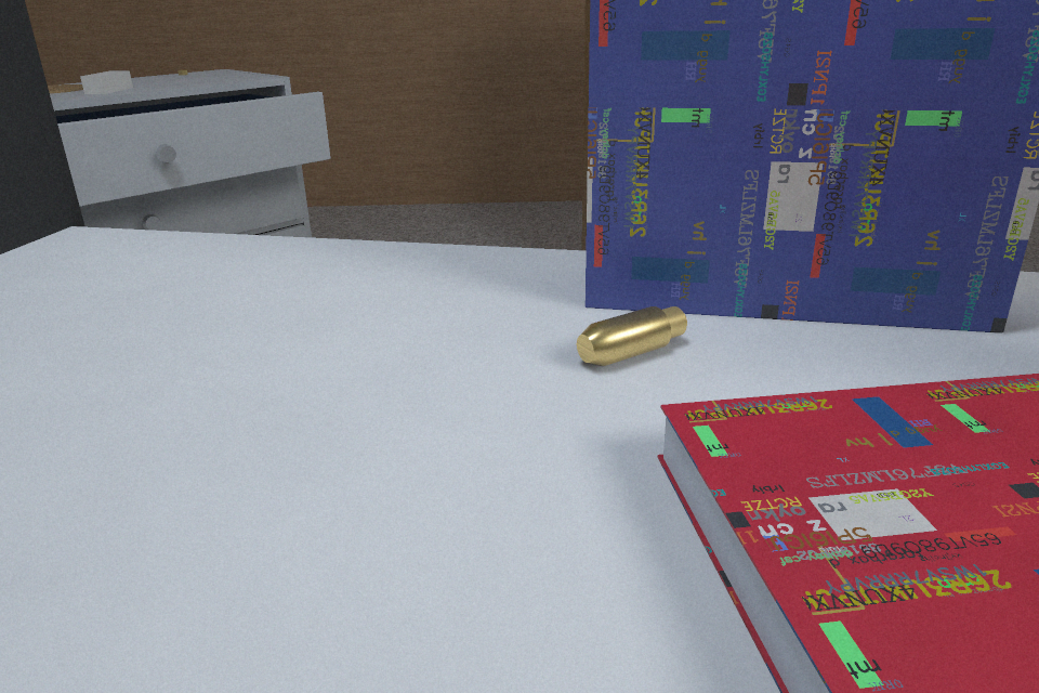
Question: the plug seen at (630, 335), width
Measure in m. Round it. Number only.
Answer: 0.02

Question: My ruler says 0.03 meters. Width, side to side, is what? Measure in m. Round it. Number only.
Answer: 0.03

